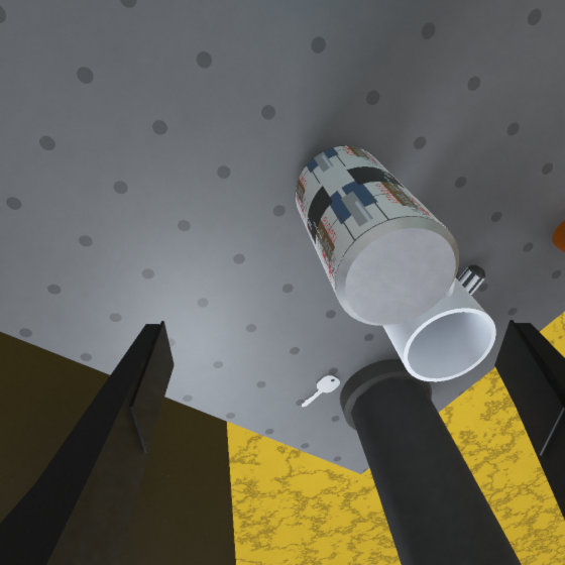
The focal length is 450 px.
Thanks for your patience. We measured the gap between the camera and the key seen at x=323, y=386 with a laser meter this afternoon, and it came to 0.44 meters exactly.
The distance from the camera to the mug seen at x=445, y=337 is 0.35 meters.
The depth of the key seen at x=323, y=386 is 0.44 meters.
